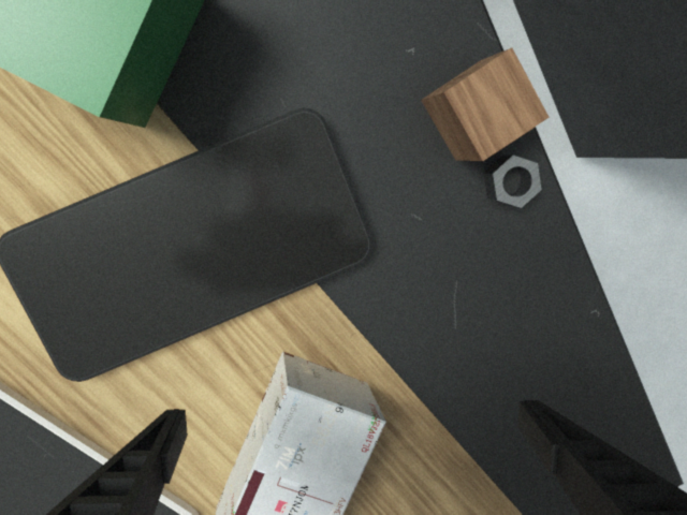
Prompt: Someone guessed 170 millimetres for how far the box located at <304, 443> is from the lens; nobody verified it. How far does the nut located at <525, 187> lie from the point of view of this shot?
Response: Approximately 246 millimetres.

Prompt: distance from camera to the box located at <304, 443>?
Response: Approximately 214 millimetres.

